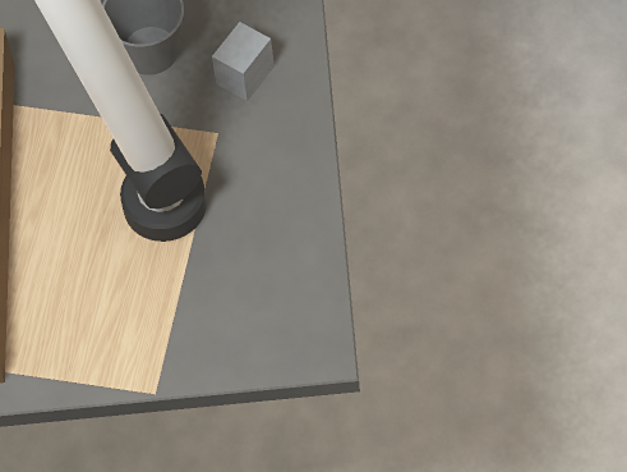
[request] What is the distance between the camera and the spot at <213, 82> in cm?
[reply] 300 cm.
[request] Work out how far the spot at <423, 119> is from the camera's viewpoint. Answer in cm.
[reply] 399 cm.
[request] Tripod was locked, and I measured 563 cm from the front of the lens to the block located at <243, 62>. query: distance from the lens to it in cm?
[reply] 563 cm.
